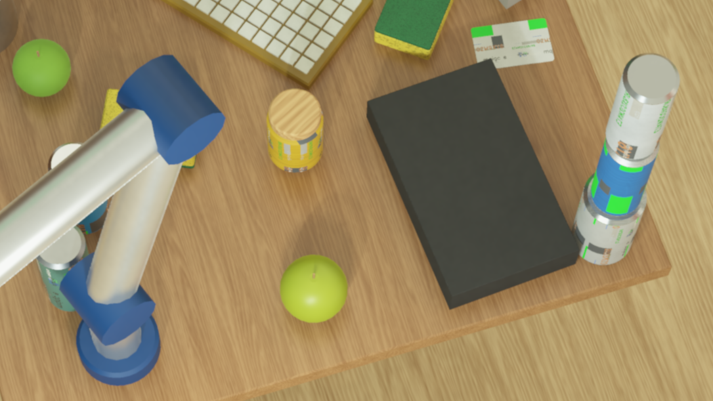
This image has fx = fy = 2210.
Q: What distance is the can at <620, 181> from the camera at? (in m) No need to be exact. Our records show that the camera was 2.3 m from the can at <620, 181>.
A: 2.3 m.
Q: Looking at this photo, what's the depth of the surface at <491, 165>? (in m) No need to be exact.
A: ~2.5 m.
